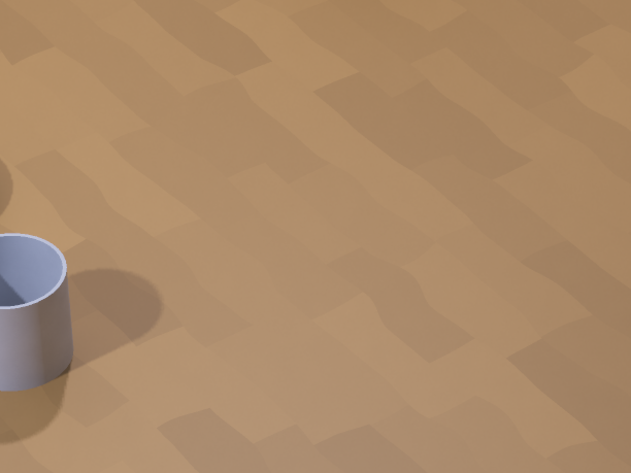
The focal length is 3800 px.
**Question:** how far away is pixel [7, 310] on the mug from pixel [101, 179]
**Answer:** The direct distance between pixel [7, 310] on the mug and pixel [101, 179] works out to 0.28m.

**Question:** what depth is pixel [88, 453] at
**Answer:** The depth of pixel [88, 453] is 2.84m.

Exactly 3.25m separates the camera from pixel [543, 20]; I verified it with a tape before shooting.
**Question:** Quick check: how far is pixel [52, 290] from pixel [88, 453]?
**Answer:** The 3D distance between pixel [52, 290] and pixel [88, 453] comes to 0.13m.

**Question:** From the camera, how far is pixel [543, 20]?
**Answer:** The scene depth at pixel [543, 20] is 3.25m.

